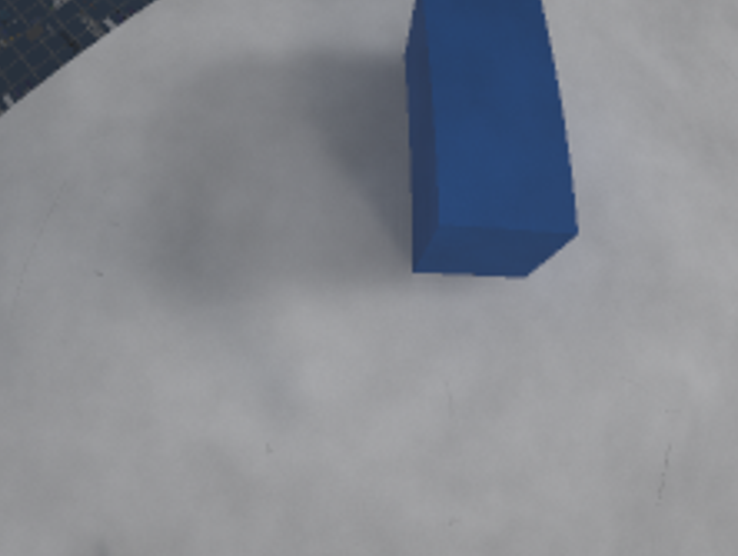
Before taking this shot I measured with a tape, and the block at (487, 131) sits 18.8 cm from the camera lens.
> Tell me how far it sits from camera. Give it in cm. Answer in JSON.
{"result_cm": 18.8}
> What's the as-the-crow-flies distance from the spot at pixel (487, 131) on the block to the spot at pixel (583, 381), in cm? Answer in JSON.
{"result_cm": 10}
